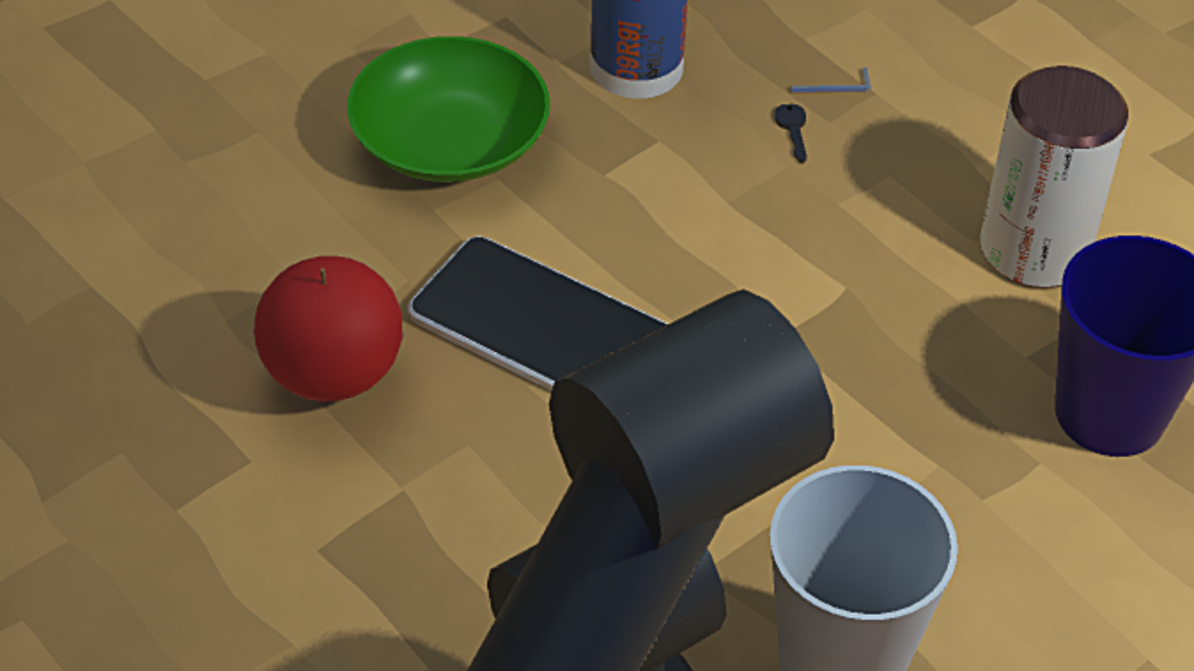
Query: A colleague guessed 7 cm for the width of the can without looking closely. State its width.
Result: 6.4 cm.
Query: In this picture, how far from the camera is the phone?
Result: 123.2 cm.
